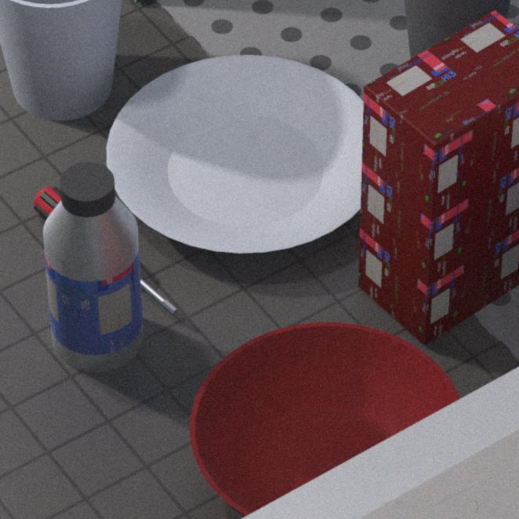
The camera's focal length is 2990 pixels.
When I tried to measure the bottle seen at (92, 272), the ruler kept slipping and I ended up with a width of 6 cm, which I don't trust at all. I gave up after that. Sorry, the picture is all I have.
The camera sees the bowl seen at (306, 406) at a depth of 170 cm.
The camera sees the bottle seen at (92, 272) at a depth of 166 cm.
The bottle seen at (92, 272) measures 5 cm across.
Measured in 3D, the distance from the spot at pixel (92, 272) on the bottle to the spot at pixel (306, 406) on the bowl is 15 cm.
